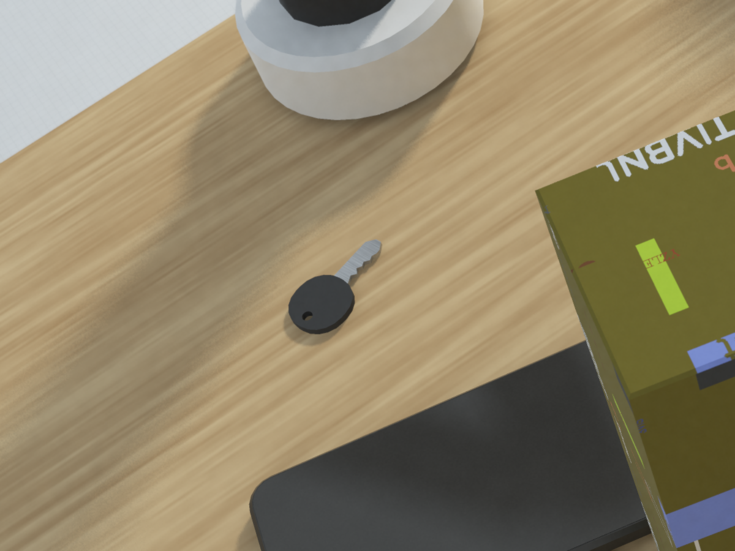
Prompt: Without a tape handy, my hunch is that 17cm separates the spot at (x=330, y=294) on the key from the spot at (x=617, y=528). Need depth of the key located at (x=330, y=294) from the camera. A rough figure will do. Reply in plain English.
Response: Seen from the camera, the key located at (x=330, y=294) lies at a depth of 60cm.

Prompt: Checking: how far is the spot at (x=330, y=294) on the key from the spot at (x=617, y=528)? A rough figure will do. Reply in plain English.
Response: In the real scene, the spot at (x=330, y=294) on the key and the spot at (x=617, y=528) are separated by 15cm, point to point.

